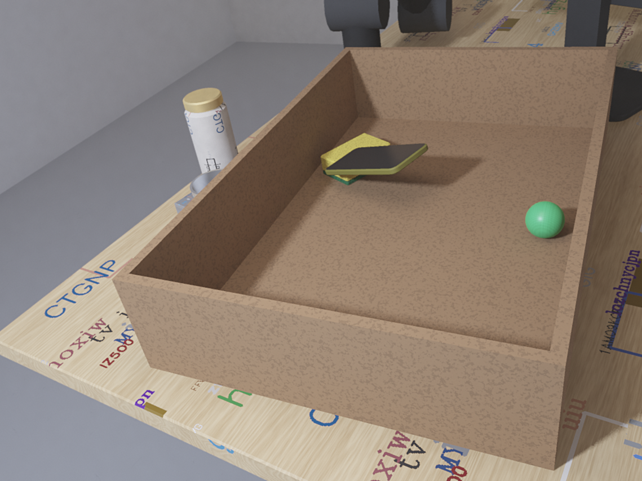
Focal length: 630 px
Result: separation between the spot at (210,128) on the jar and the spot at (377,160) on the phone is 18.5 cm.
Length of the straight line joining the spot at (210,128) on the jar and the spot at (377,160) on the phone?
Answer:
18.5 cm
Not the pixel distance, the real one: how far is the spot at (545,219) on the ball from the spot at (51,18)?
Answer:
221.1 cm
